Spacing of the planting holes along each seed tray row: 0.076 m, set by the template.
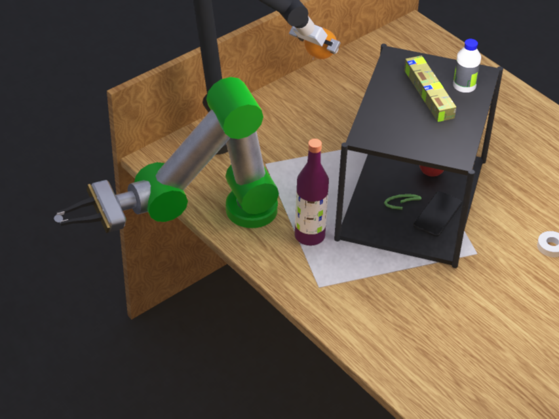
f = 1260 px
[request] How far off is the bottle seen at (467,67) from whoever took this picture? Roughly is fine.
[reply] roughly 3 m
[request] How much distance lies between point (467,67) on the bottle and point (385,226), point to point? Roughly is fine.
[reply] roughly 0.4 m
